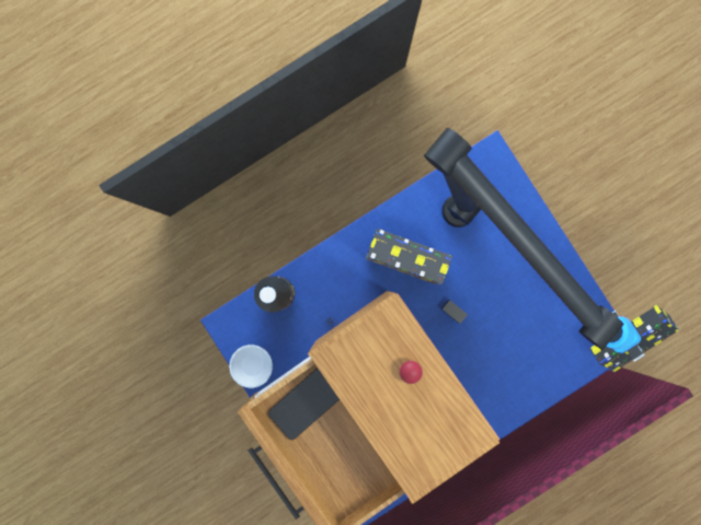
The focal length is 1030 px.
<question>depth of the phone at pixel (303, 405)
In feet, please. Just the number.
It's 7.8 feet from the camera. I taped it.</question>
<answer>7.8</answer>
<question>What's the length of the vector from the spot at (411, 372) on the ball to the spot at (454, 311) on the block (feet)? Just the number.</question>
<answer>1.8</answer>
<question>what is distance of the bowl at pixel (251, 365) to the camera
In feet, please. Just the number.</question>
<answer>8.9</answer>
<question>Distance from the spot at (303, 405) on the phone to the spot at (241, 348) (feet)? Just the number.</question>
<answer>1.2</answer>
